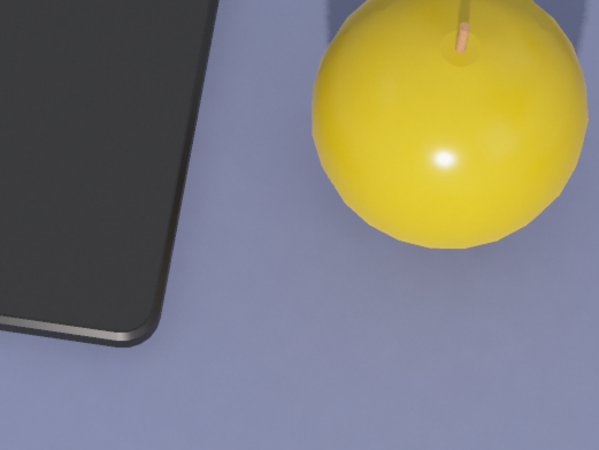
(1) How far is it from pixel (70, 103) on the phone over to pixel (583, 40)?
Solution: 5.6 inches
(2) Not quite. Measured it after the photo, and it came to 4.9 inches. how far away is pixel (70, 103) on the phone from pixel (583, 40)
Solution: 4.9 inches
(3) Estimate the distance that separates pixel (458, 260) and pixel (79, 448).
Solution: 3.8 inches
